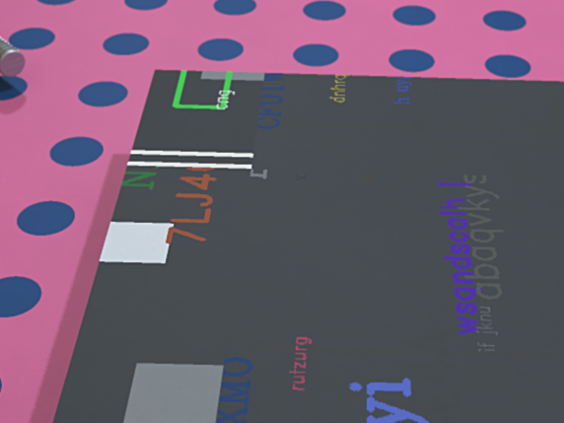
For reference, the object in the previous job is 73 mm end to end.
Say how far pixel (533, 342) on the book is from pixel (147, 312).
71 mm
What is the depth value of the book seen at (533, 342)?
201 mm
